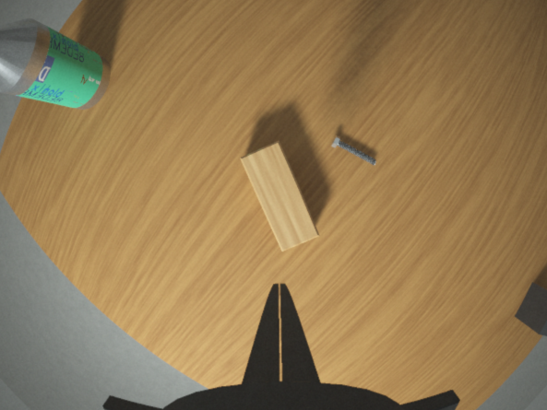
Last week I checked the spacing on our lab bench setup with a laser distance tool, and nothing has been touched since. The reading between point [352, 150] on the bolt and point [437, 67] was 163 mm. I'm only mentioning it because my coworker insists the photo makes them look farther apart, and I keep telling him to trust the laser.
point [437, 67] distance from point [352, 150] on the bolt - 163 mm.
